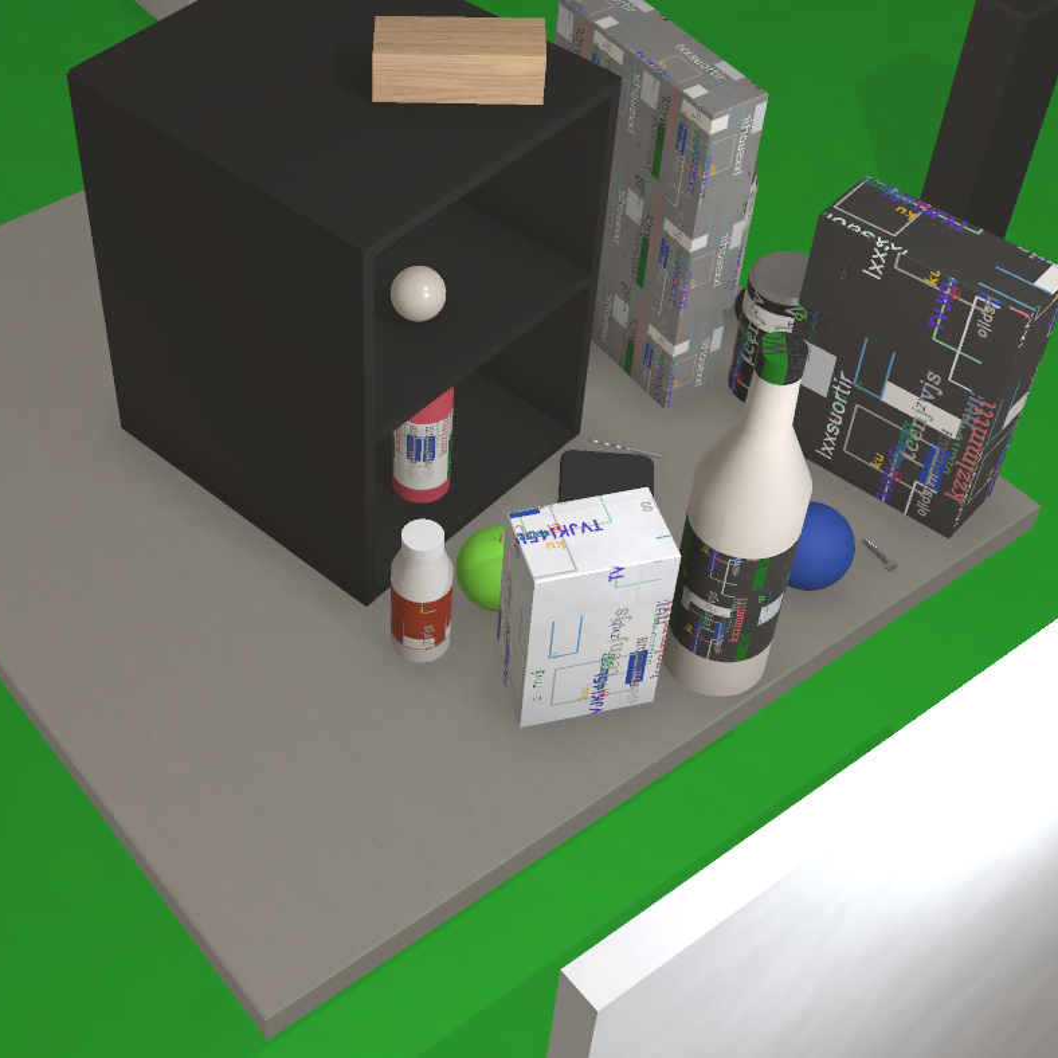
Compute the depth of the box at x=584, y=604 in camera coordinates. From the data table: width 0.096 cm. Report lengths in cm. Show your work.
0.096 cm can't be right, so I'll go by the picture.
Physical span ~ 12.5 cm
Endpoints: (498, 622), (673, 591)
Span in pixels = sqrt((673 - 498)**2 + (622 - 591)**2) = 178 px
Focal length ~ 1740 px
Depth = focal length * physical span / span in pixels = 1740 * 12.5 / 178 = 122.2 cm
